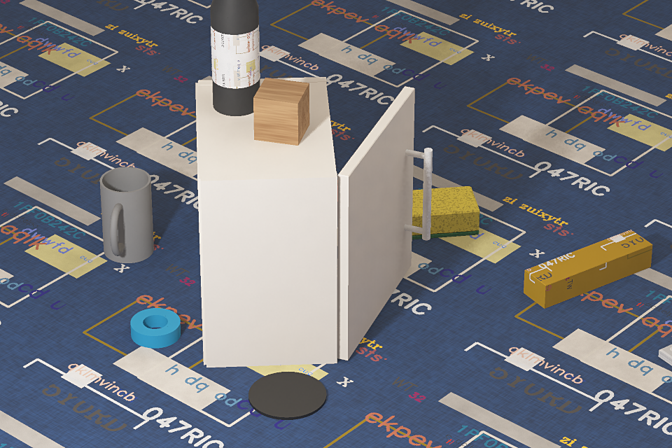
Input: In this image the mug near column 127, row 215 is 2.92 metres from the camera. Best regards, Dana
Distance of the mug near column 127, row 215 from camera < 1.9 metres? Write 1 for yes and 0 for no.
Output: 0
